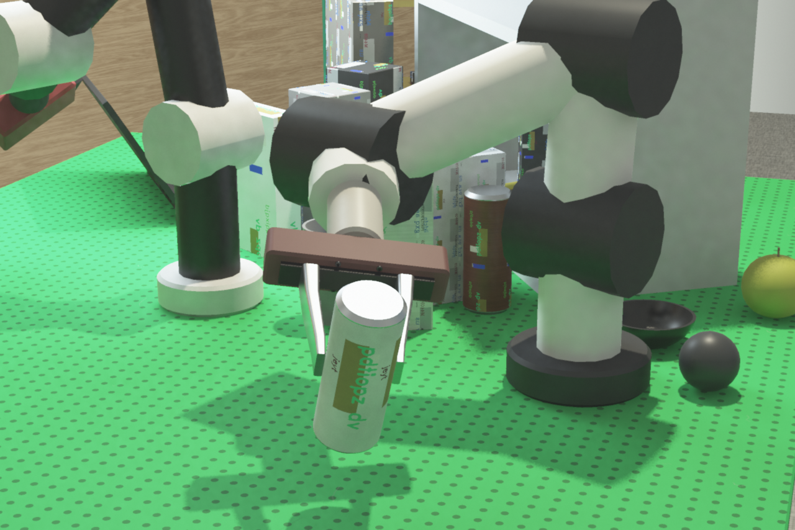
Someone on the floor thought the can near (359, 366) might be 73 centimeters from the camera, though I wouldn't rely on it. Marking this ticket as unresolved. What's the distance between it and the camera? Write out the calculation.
Actual size ≈ 5.1 cm
Edge pixels: (325, 360), (393, 374)
Apparent size = √((393 - 325)² + (374 - 360)²) = 69 px
Focal length ≈ 1400 px
Distance from the camera = focal length · actual size / apparent size = 1400 · 5.1 / 69 = 103.5 cm
